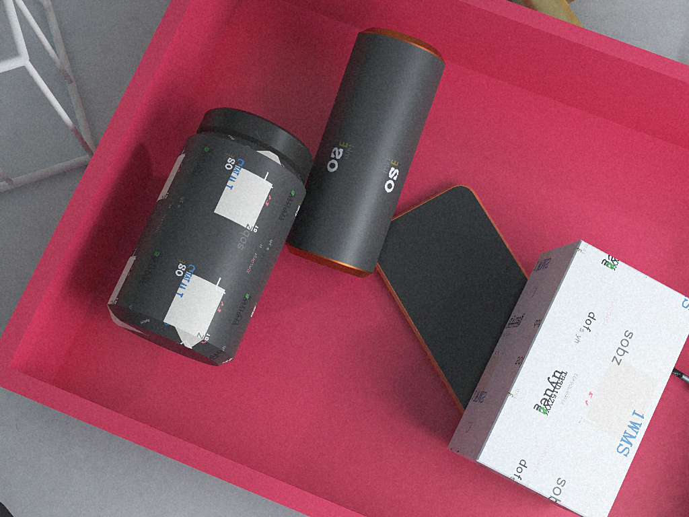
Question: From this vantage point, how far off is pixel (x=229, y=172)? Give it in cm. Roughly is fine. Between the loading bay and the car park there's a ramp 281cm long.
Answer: 47cm.

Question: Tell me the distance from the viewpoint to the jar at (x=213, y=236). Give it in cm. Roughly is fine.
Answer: 46cm.

